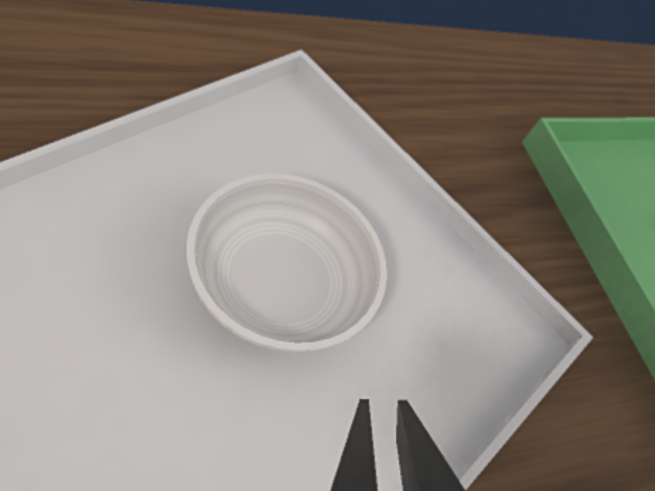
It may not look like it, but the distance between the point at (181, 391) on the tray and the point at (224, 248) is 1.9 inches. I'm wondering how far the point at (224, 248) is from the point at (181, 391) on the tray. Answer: 1.9 inches.
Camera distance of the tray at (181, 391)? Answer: Approx. 6.8 inches.
